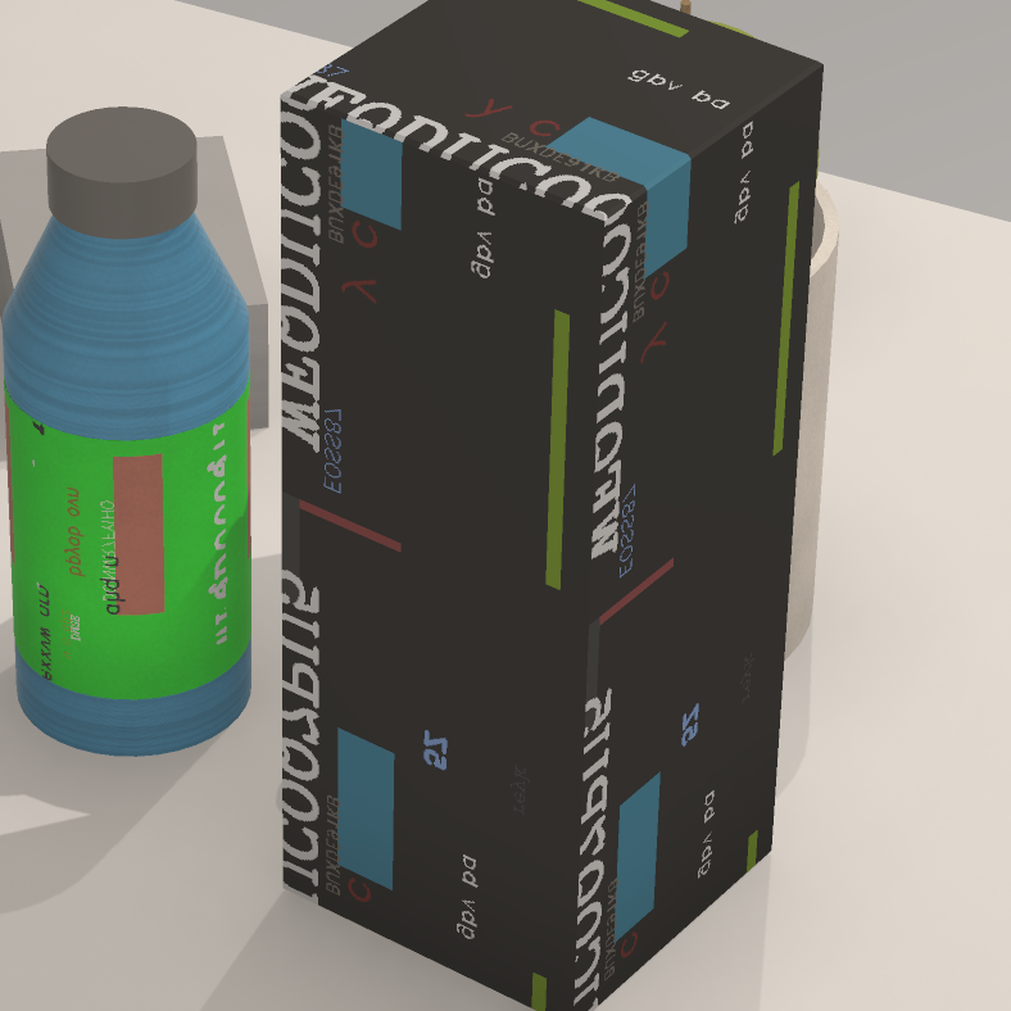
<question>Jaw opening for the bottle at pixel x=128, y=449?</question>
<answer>4.9 cm</answer>
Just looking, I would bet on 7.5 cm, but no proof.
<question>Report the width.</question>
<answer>4.9 cm</answer>
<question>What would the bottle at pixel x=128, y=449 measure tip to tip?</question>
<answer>14 cm</answer>
